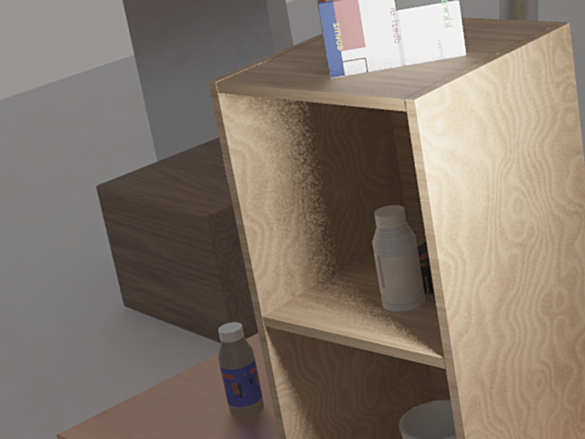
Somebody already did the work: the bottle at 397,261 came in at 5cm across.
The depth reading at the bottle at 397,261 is 174cm.
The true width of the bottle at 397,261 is 5cm.
